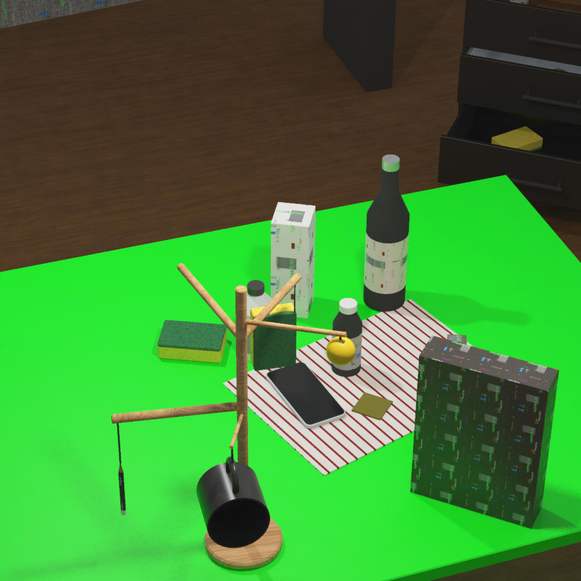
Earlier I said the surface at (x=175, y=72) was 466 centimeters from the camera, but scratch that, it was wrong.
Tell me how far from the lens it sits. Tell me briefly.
About 515 centimeters.
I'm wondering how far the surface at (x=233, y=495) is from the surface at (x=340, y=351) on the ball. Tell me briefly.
25 centimeters
